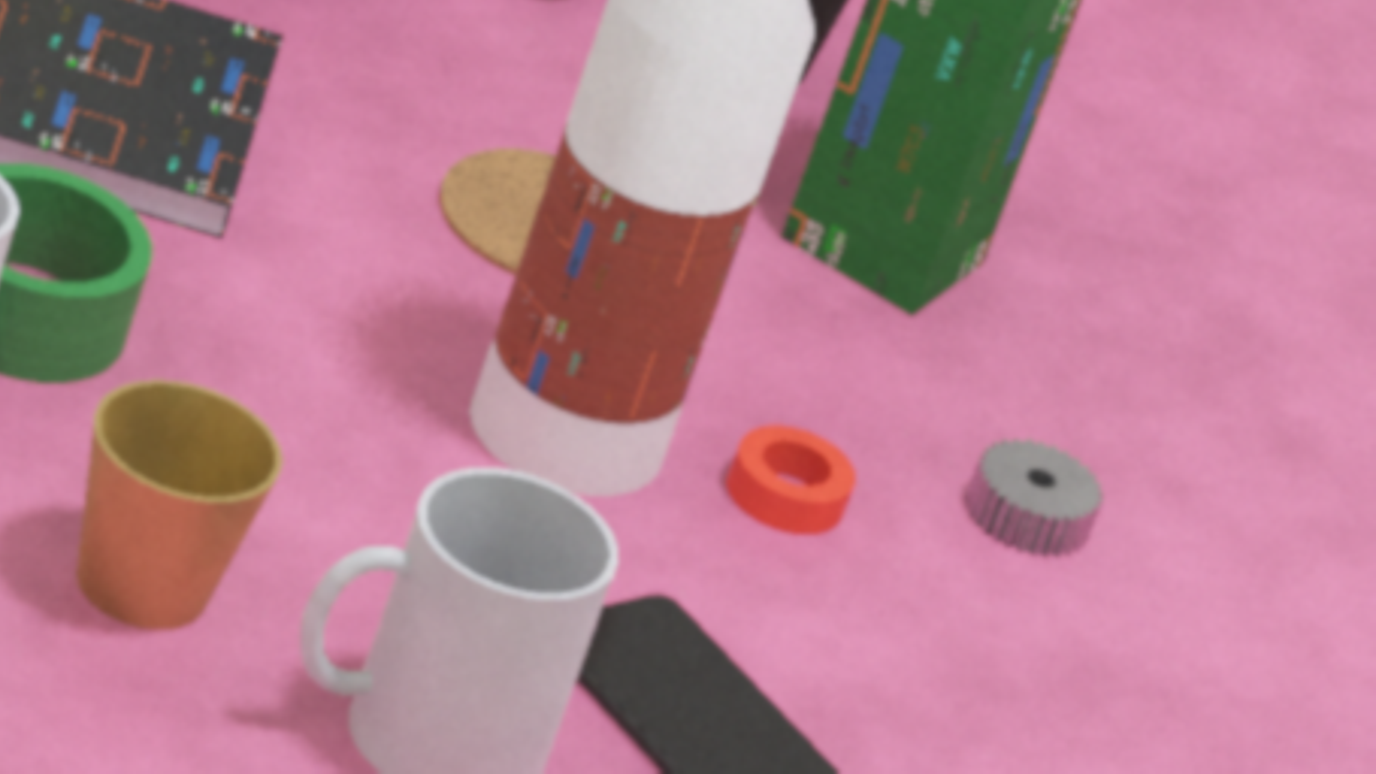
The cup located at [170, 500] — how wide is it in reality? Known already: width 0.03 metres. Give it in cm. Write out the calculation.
Actual size = 3.0 cm (from the question)
There's nothing to calculate: the width is 3.0 cm.
